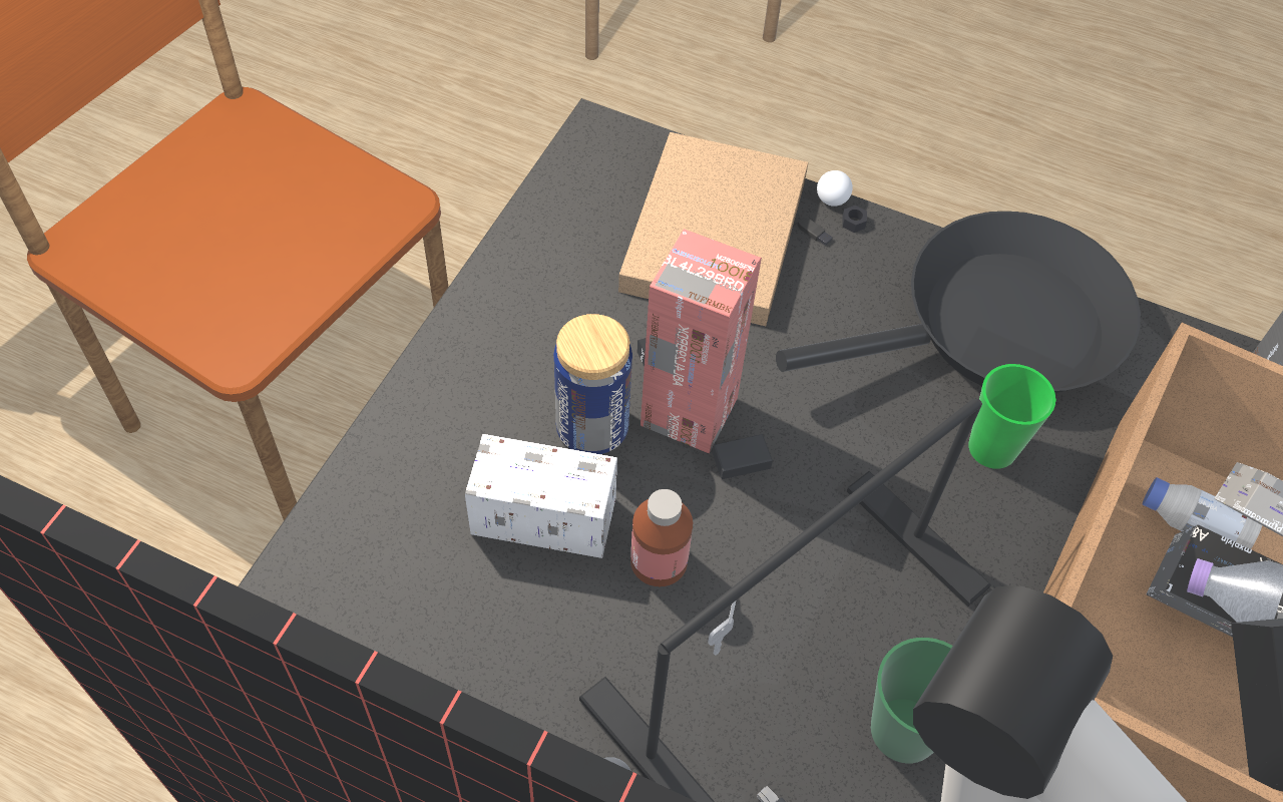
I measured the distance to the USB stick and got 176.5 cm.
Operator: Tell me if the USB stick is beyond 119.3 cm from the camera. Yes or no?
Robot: yes
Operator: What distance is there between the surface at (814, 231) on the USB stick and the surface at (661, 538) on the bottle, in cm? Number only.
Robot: 56
